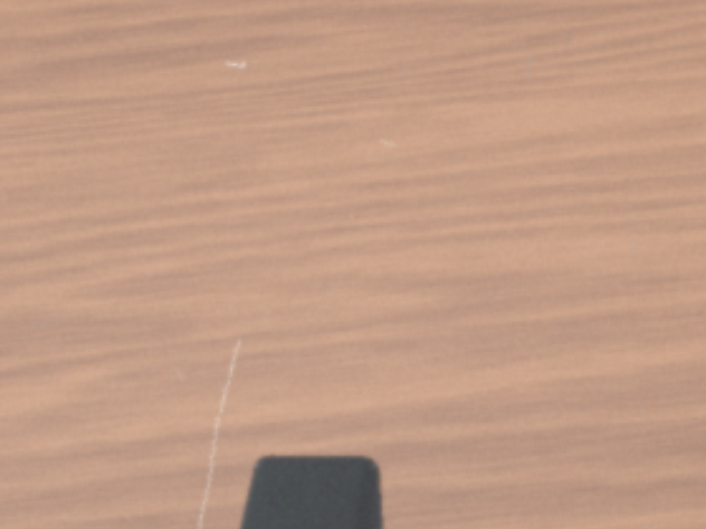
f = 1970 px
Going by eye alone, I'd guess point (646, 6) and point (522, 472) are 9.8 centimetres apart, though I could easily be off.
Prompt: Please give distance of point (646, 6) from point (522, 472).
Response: 7.4 centimetres.

